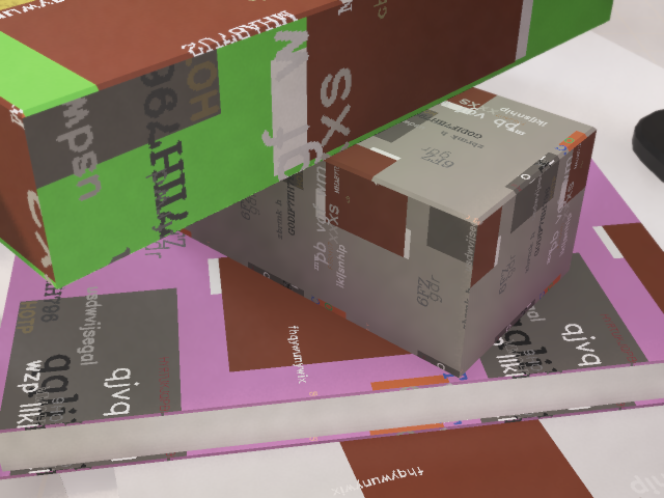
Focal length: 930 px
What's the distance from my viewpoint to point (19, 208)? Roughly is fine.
0.17 meters or so.

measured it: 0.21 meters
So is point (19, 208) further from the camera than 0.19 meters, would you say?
Yep.

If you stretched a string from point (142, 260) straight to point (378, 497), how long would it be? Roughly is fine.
Straight line: 0.12 meters.

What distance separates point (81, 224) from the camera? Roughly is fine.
That's 0.21 meters.

